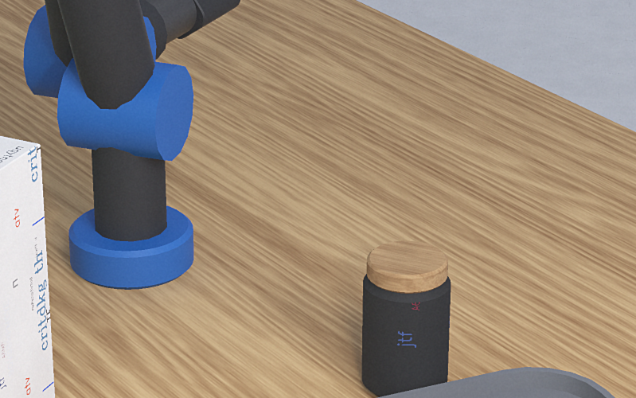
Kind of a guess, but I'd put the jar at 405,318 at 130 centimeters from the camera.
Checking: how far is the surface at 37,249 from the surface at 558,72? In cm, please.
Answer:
roughly 252 centimeters
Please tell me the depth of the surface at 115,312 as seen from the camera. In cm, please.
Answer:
roughly 163 centimeters
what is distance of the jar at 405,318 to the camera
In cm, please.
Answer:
roughly 146 centimeters
